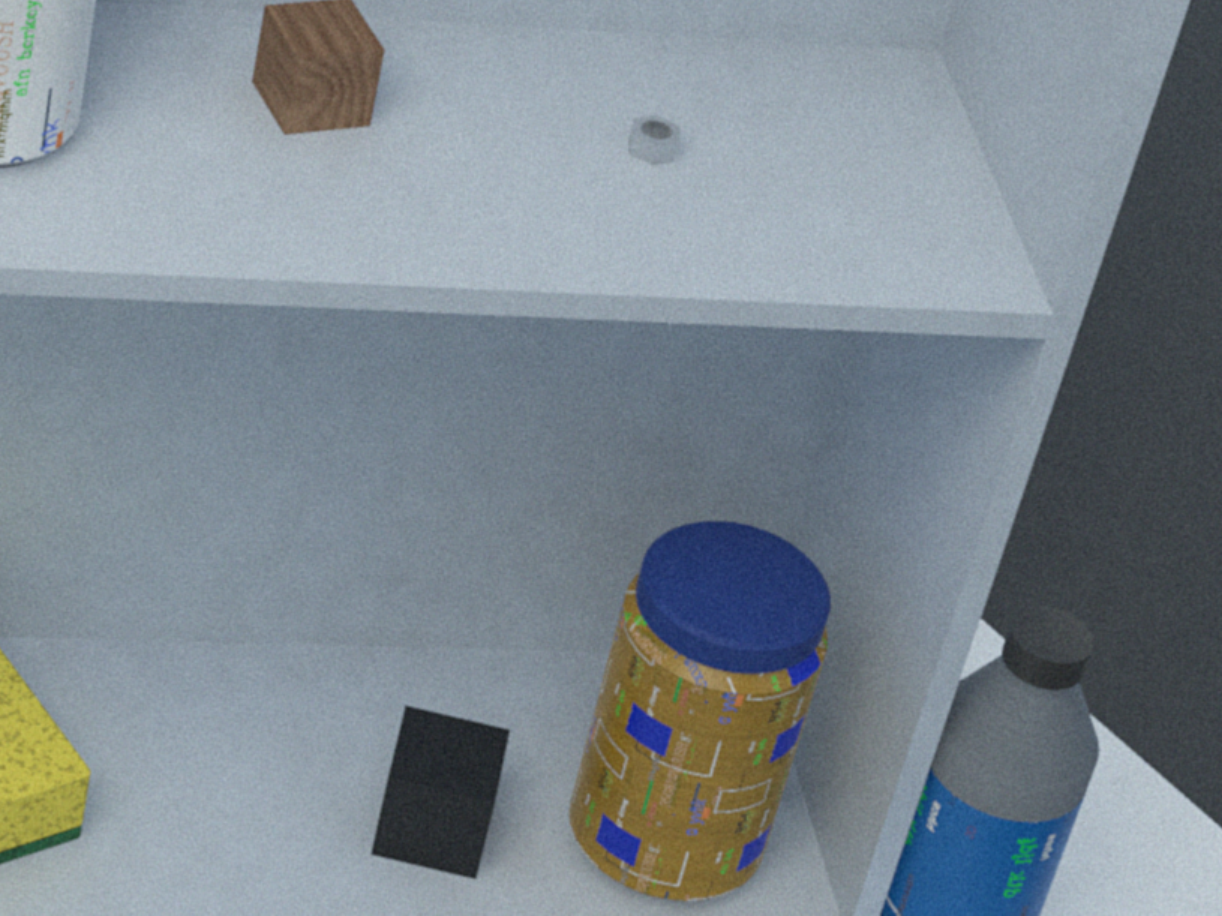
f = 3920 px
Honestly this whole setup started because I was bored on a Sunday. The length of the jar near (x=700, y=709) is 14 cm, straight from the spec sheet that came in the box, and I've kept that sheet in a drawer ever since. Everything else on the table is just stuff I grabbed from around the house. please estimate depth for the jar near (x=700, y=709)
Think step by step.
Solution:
Physical size ≈ 14.0 cm (given)
Edge pixels: (642, 893), (755, 526)
Size in the image = √((755 - 642)² + (893 - 526)²) = 384 px
Distance = focal length × physical size / size in the image = 3920 × 14.0 / 384 = 142.9 cm
